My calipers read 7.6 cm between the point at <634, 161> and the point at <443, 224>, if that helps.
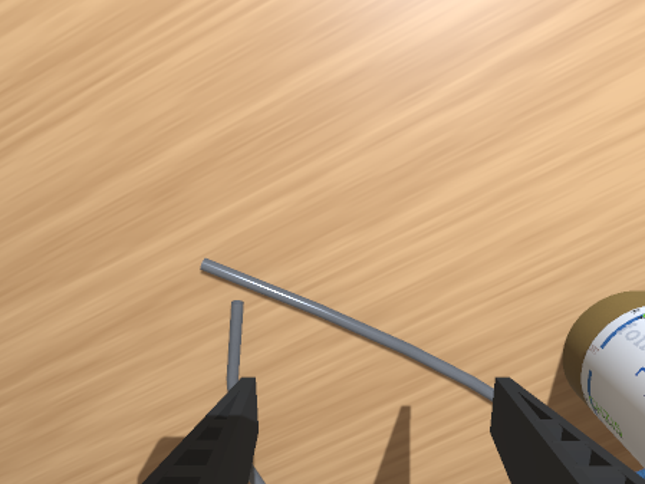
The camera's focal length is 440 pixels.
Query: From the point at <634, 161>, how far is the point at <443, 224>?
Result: 7.6 cm.
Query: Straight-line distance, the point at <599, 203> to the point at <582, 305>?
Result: ~4.2 cm.
